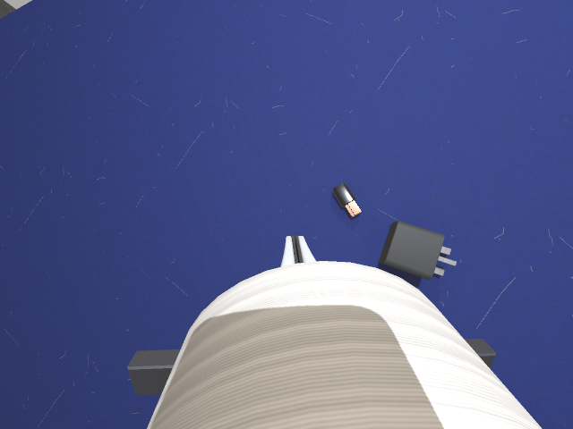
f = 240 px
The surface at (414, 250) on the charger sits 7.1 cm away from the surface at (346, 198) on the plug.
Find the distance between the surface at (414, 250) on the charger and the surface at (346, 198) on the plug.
7.1 cm.
